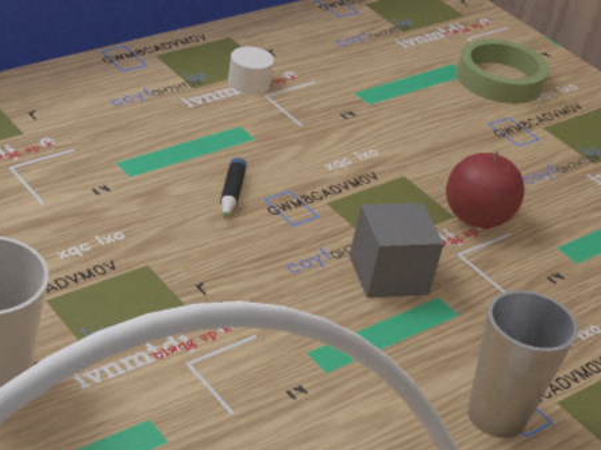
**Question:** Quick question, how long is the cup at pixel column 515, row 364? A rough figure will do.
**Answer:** It comes to about 11 centimeters.

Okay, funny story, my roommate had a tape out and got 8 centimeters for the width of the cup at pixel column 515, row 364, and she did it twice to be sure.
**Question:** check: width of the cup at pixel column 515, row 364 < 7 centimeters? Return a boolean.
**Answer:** false

